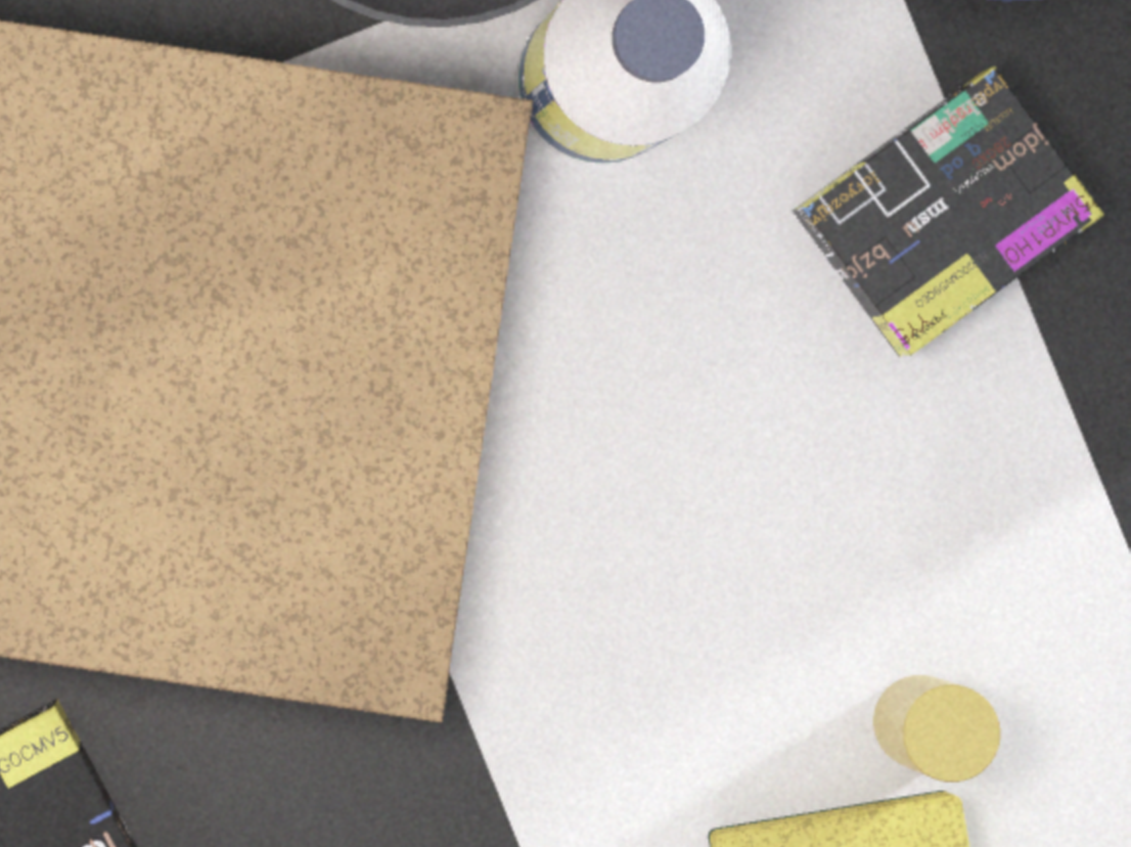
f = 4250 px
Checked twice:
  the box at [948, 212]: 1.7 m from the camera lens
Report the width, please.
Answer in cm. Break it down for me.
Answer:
Depth = 170.0 cm (your figure)
Endpoints: (848, 285), (1047, 139)
Size in pixels = sqrt((1047 - 848)**2 + (285 - 139)**2) = 247 px
Physical size = depth * size in pixels / focal length = 170.0 * 247 / 4250 = 9.9 cm
